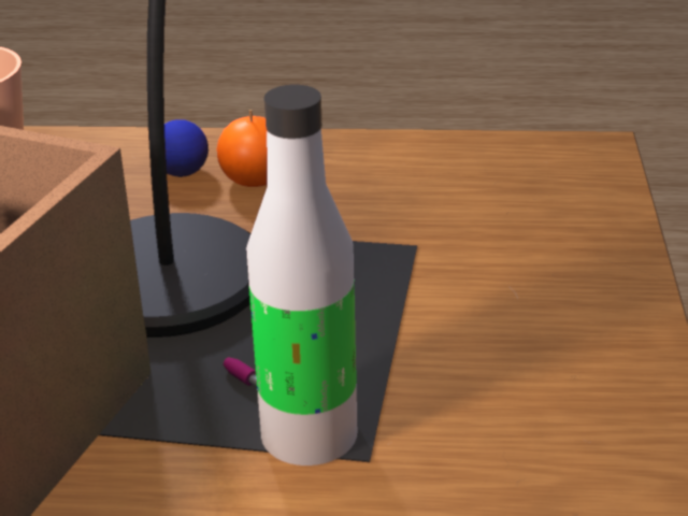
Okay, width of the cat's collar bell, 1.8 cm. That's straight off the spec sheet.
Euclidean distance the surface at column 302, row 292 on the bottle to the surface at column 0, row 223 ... 23 cm
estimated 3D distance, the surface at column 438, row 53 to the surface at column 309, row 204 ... 237 cm
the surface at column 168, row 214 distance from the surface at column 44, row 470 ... 23 cm
